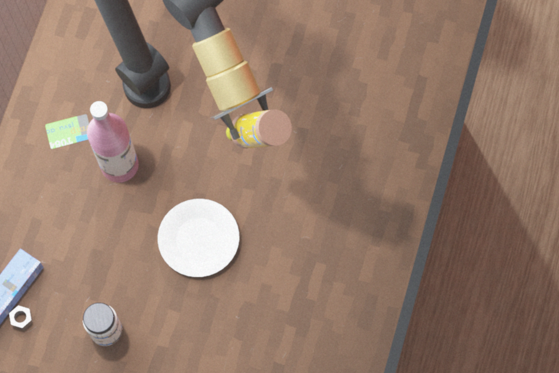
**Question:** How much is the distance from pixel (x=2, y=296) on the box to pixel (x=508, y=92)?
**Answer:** 1.69 m

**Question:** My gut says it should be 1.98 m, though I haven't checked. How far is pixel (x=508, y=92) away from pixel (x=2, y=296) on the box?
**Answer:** 1.69 m

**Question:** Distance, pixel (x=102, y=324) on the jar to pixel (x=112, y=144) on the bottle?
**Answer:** 0.34 m

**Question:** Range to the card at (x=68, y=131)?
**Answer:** 2.95 m

